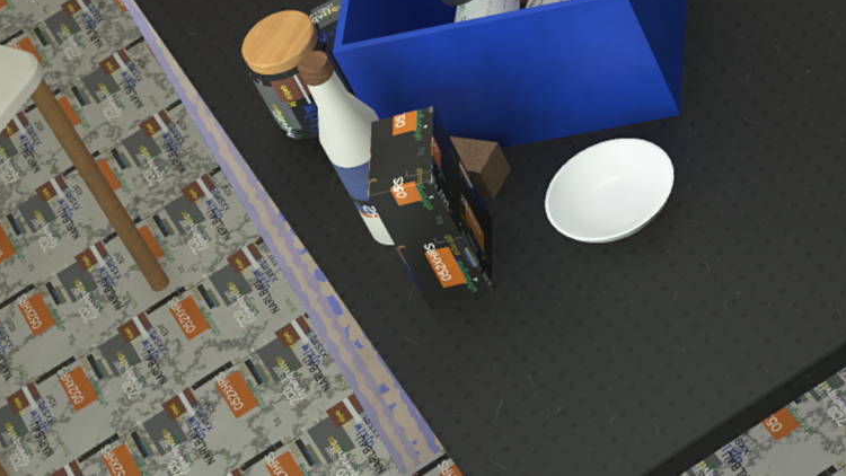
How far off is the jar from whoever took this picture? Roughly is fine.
326 centimeters

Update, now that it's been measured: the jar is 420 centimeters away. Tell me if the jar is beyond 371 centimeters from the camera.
yep

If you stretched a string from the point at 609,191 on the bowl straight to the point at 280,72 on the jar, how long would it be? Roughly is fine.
48 centimeters

